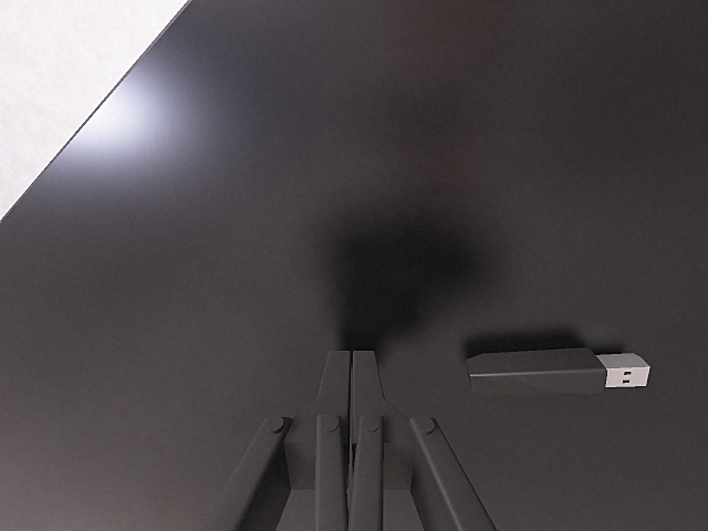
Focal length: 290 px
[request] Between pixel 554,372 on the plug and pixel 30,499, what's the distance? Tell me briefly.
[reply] Estimated: 42.1 centimetres.
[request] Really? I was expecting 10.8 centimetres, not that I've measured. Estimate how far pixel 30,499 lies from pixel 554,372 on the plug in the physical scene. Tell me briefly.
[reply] They're about 42.1 centimetres apart.
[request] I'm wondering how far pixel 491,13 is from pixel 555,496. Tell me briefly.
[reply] ~18.9 centimetres
